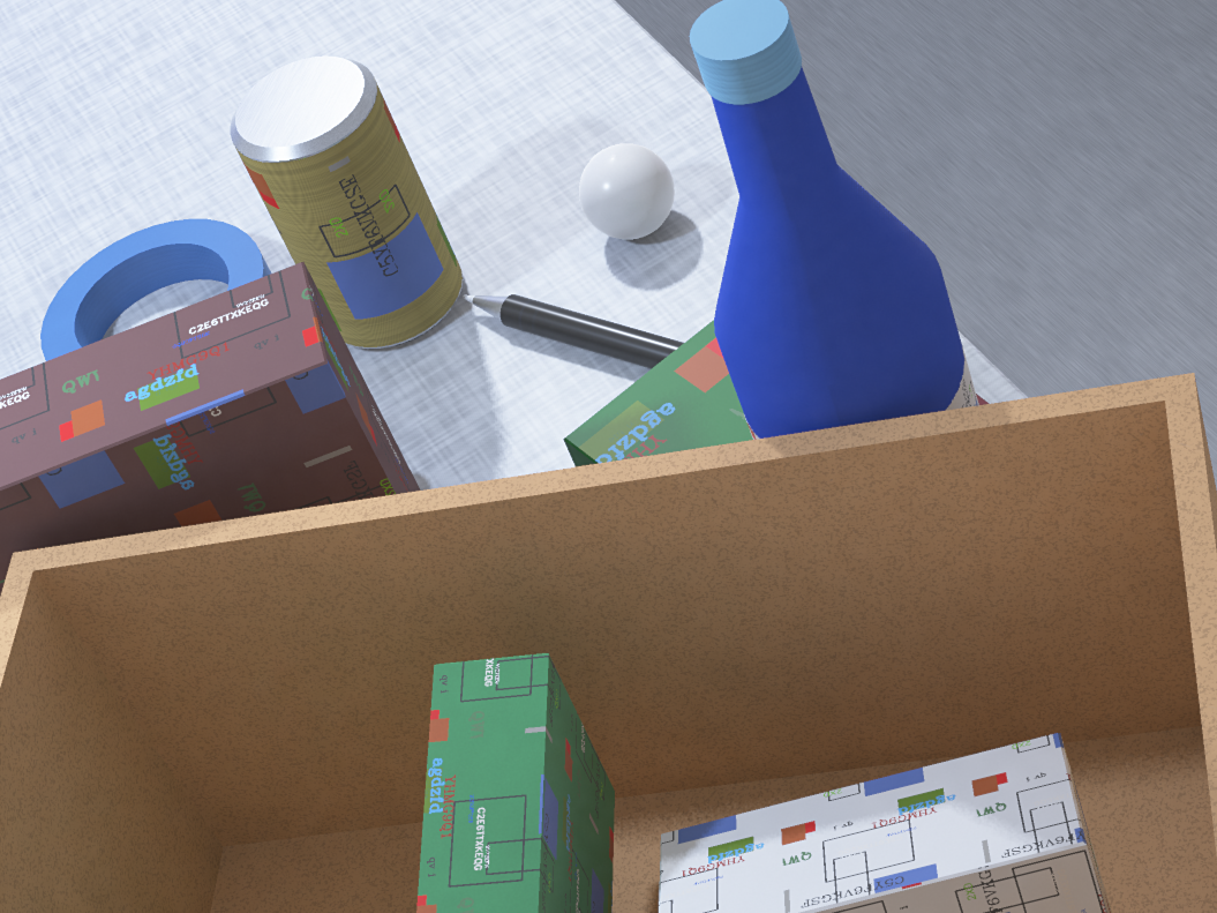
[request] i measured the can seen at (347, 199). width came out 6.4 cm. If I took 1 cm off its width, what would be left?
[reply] 5.4 cm
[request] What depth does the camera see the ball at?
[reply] 115.5 cm
